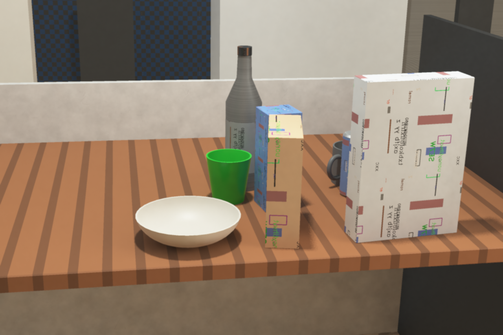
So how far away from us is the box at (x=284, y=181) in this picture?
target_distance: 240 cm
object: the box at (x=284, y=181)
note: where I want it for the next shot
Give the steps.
Physical size ≈ 24.4 cm
Edges: (282, 248), (286, 115)
Apparent size = sqrt((286 - 282)^2 + (248 - 115)^2) = 133 px
Focal length ≈ 750 px
Distance = focal length * physical size / apparent size = 750 * 24.4 / 133 = 137.6 cm
